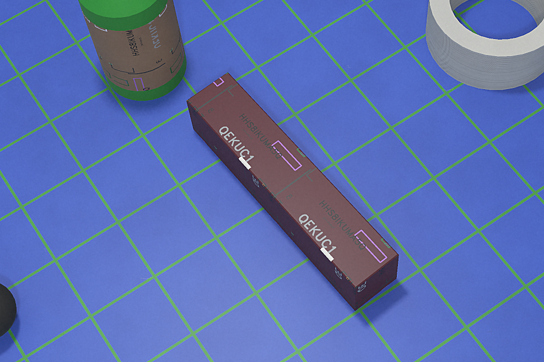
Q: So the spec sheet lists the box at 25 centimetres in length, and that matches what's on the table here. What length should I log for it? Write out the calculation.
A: Actual size ≈ 25.0 cm (your figure)
So the length is 25.0 cm.
